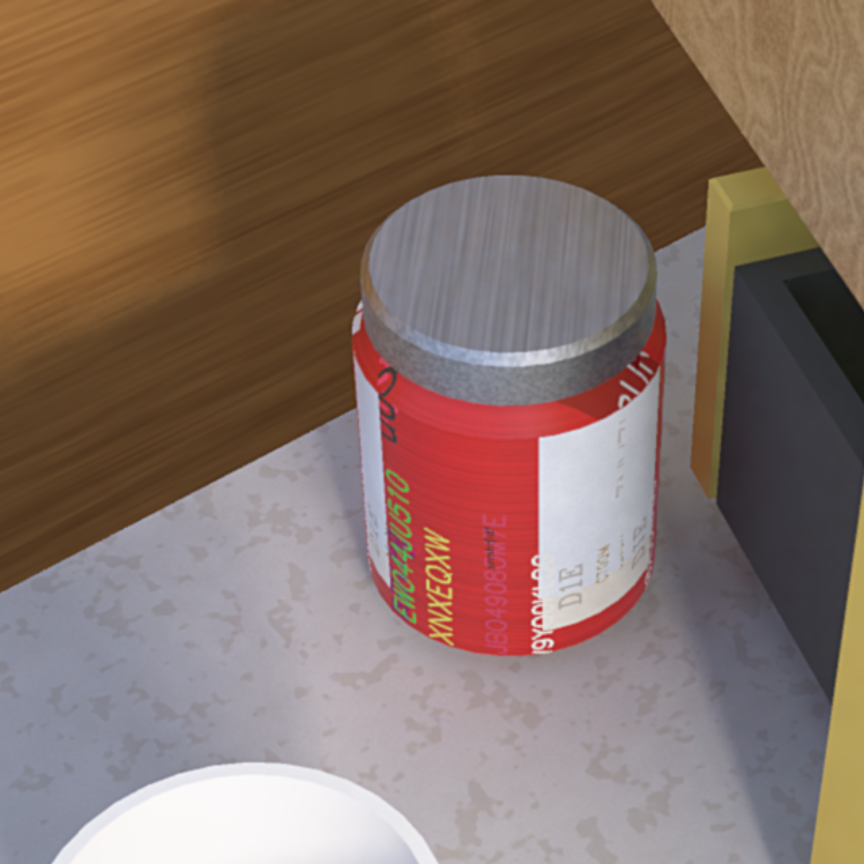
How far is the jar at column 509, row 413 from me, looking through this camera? approximately 500 mm
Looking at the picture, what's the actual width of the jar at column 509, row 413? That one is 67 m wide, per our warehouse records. Roughly 67 mm. The 67 m figure must have the wrong number or unit.
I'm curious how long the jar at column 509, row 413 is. approximately 110 mm
